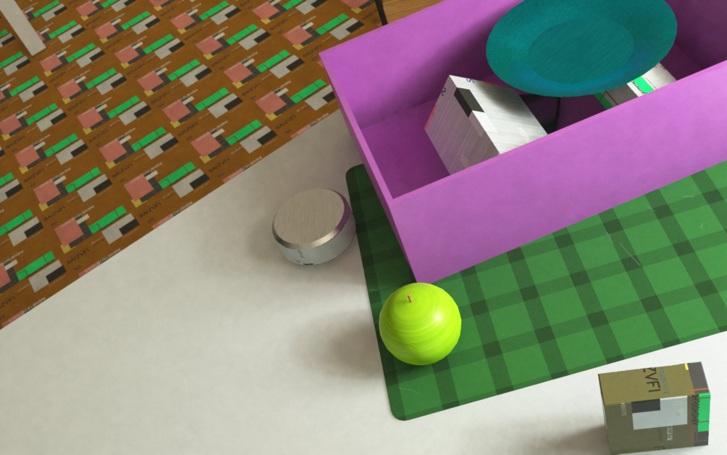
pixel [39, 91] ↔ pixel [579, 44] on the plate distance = 213.4 cm
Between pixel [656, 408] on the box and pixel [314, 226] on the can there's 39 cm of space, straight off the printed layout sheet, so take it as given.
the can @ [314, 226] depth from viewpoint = 86.2 cm
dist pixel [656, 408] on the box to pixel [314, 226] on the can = 39 cm
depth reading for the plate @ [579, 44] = 85.9 cm
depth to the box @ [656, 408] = 60.2 cm
